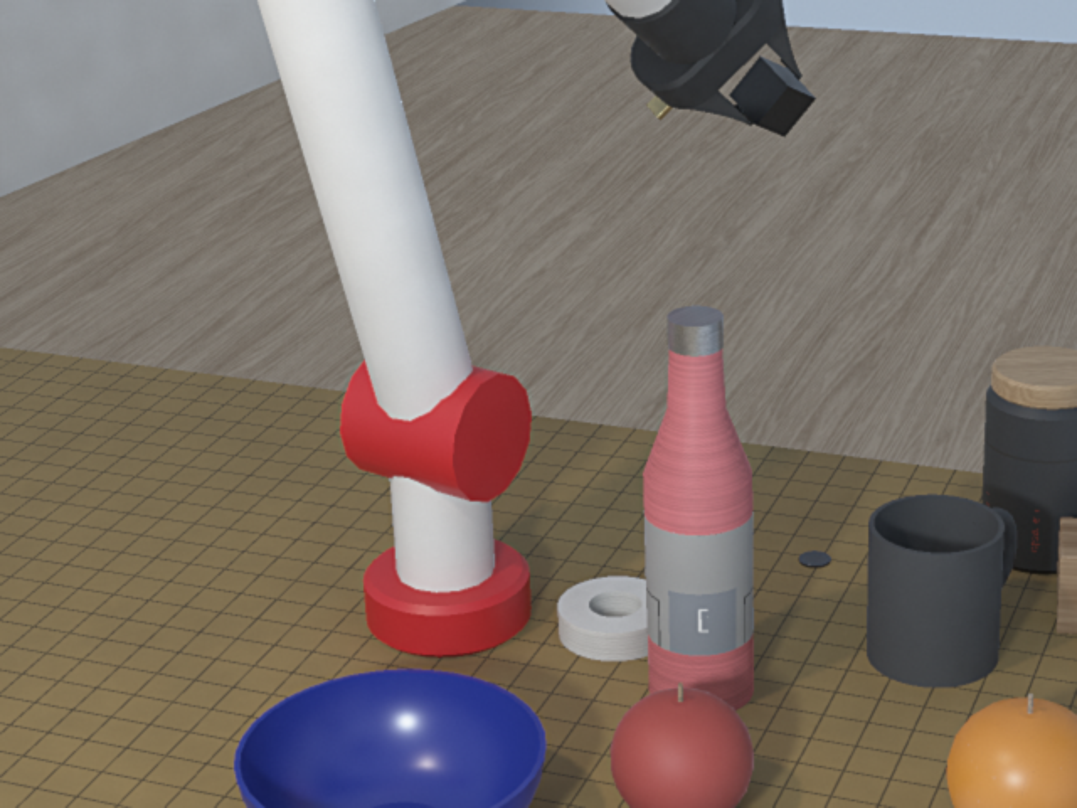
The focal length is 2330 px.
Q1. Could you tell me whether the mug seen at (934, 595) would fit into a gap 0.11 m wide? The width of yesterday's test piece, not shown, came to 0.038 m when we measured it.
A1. yes

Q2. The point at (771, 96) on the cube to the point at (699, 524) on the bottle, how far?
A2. roughly 0.44 m

